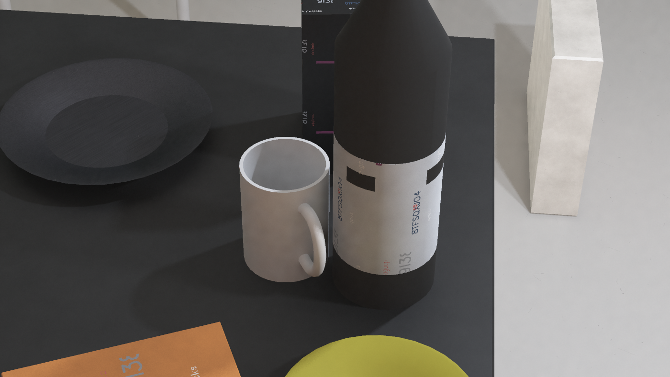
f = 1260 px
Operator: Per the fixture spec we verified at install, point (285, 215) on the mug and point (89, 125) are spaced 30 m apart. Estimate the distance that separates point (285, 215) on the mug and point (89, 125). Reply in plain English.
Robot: Roughly 30.4 centimeters. The 30 m figure must have the wrong number or unit.
